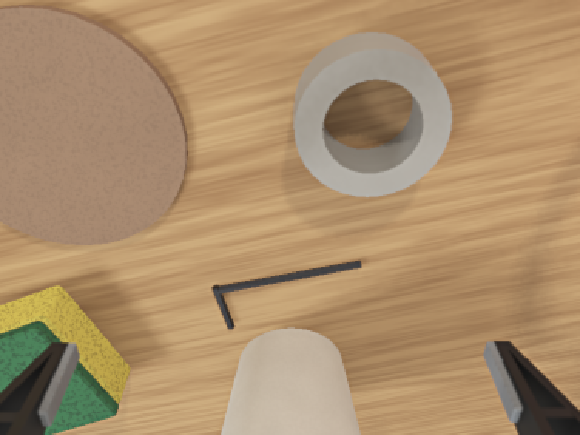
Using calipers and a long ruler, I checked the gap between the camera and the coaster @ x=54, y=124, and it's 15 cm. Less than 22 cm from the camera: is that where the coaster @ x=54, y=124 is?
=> Yes.
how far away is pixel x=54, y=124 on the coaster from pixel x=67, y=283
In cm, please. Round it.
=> 6 cm.
